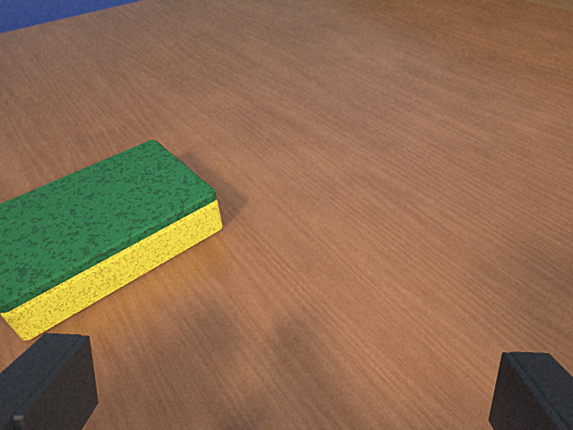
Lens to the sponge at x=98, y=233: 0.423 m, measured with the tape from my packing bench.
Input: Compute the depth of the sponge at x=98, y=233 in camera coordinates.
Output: 0.423 m
